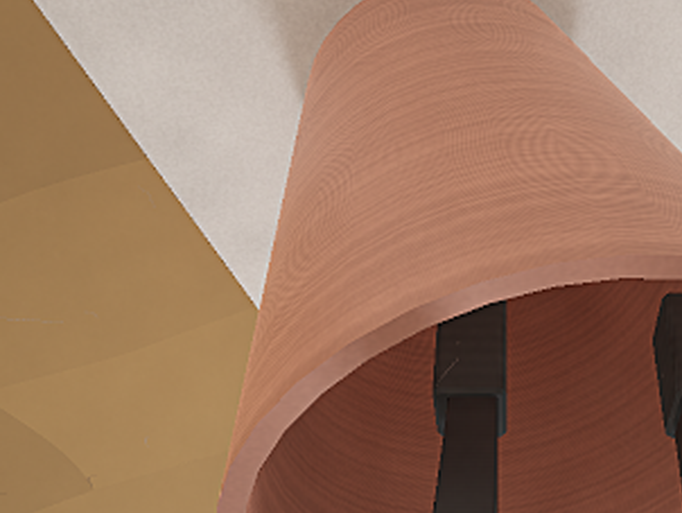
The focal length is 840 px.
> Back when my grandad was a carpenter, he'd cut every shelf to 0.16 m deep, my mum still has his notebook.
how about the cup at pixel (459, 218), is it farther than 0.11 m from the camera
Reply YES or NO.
NO
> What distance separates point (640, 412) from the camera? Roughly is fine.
Its depth is about 0.14 m.
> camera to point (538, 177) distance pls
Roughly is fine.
Estimated at 0.09 m.
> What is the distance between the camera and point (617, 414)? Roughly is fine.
0.14 m, roughly.
